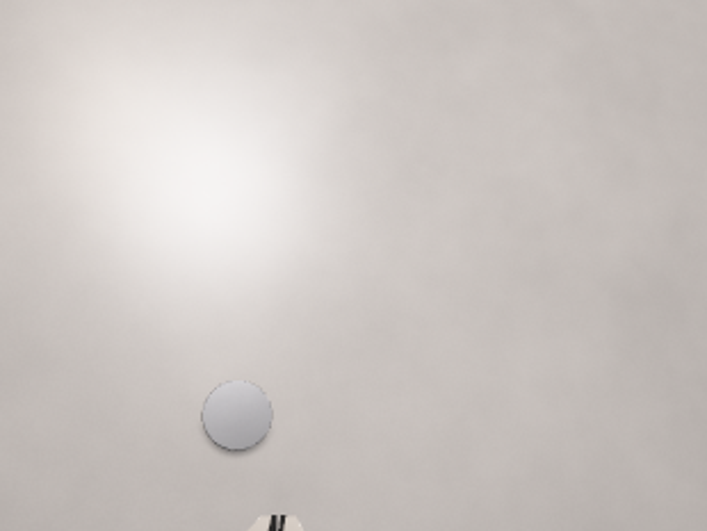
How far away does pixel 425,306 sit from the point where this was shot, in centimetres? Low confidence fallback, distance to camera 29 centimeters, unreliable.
Pixel 425,306 sits about 24.8 centimeters away.
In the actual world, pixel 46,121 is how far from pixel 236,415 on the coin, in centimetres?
Straight line: 11.9 centimeters.
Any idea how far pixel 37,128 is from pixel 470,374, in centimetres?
I'd say 17 centimeters.
